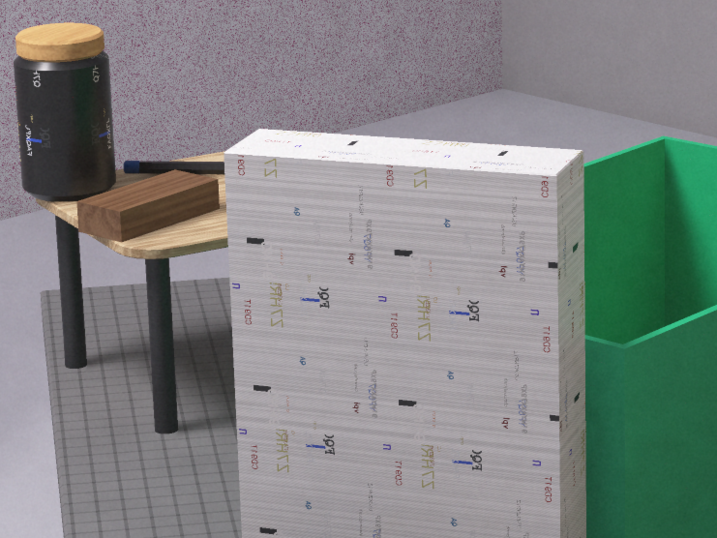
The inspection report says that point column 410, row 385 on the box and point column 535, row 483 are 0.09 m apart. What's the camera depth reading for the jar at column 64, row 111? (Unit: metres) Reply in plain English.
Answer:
Relative to the camera, the jar at column 64, row 111 sits at a depth of 2.05 m.
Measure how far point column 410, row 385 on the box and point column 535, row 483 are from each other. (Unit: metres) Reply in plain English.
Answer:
In the real scene, point column 410, row 385 on the box and point column 535, row 483 are separated by 0.09 m, point to point.
